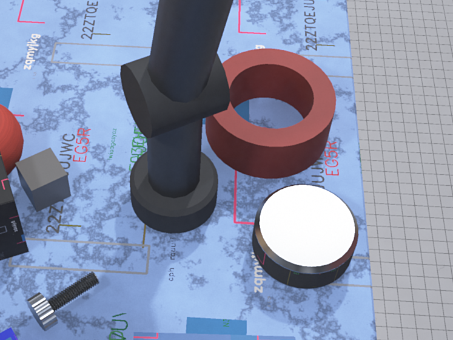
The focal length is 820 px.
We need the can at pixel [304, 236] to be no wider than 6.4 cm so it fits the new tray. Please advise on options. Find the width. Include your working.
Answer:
Depth ≈ 66.3 cm
Edges: (254, 224), (354, 249)
Apparent size = sqrt((354 - 254)^2 + (249 - 224)^2) = 103 px
True size = depth * apparent size / focal length = 66.3 * 103 / 820 = 8.3 cm
